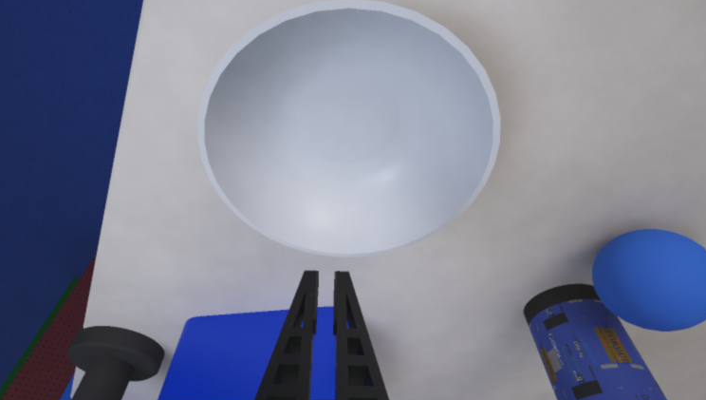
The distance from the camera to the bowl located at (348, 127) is 8 in.
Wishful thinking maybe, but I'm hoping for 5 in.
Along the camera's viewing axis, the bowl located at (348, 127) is 8 in out.
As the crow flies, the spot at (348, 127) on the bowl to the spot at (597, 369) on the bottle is 10 in.
